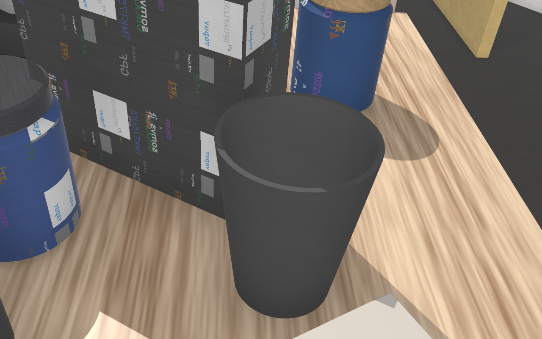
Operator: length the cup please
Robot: Looks like 12 cm.
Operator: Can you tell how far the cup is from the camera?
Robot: It's roughly 24.3 cm from the lens.
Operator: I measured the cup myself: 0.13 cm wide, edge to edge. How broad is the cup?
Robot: It looks closer to 7.3 cm, so I'd double-check that 0.13 cm.
